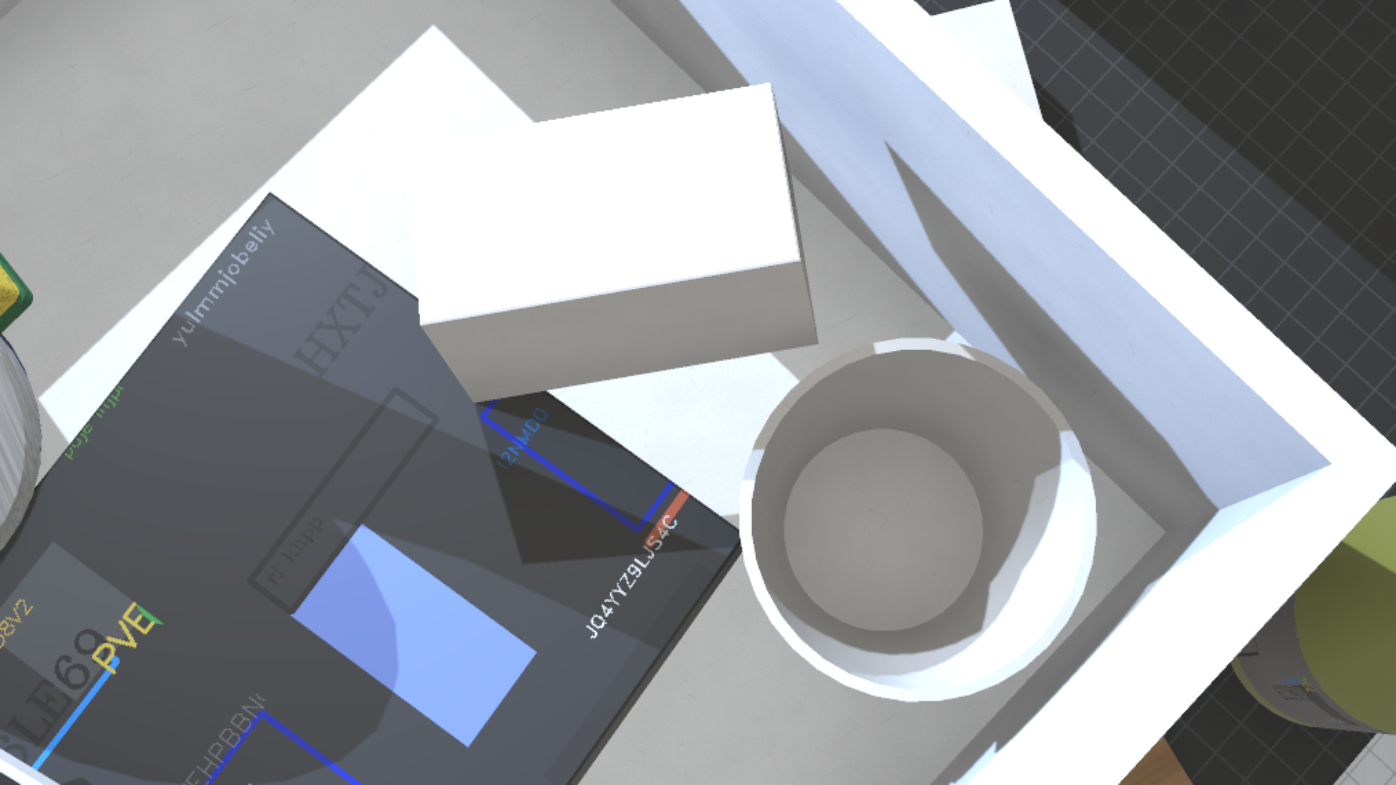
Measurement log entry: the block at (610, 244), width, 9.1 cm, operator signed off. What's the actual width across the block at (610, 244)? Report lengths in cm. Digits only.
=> 9.1
